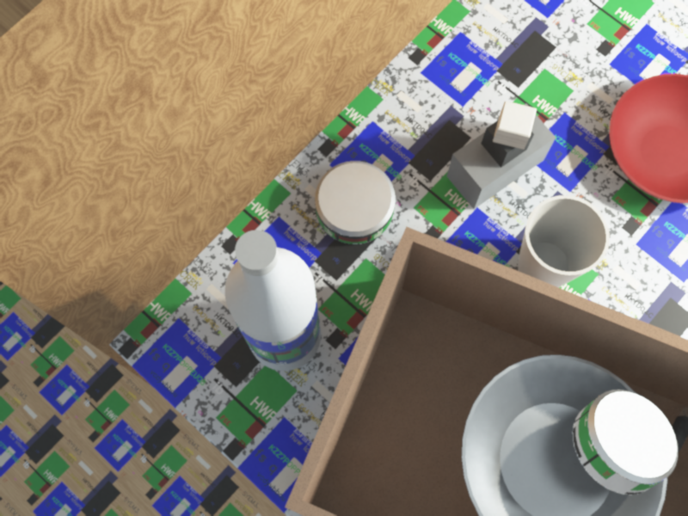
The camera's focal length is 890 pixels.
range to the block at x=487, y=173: 91.4 cm
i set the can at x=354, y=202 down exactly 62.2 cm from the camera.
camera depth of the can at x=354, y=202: 62.2 cm
